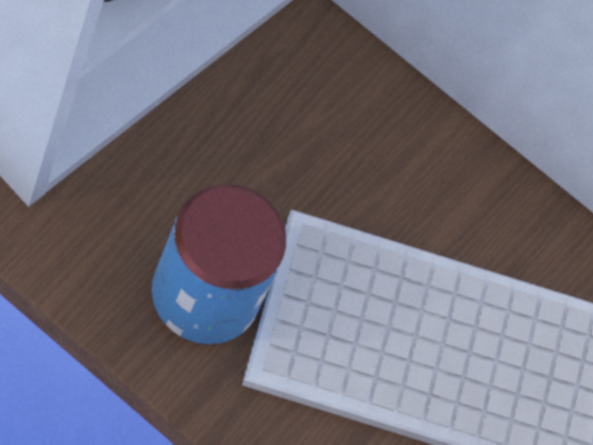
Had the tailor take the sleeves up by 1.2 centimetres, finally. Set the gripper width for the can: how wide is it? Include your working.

Depth ≈ 232.7 cm
Edges: (168, 240), (268, 287)
Apparent size = √((268 − 168)² + (287 − 240)²) = 110 px
Focal length ≈ 3580 px
Actual size = depth × apparent size / focal length = 232.7 × 110 / 3580 = 7.2 cm
